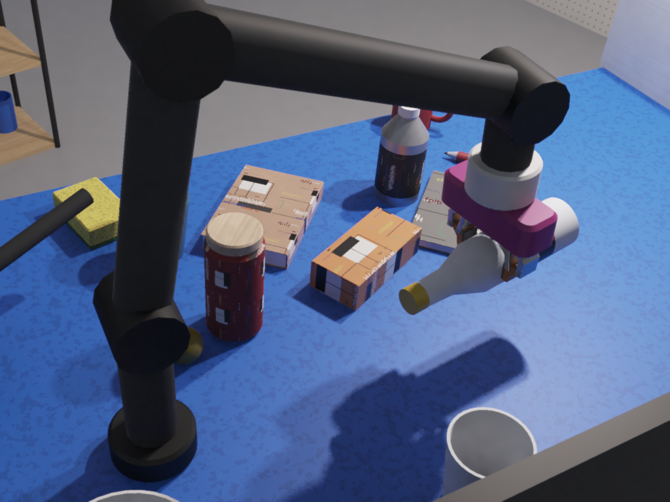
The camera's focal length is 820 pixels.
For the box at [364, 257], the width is 8.2 centimetres.
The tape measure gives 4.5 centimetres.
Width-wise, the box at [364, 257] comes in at 4.5 centimetres.
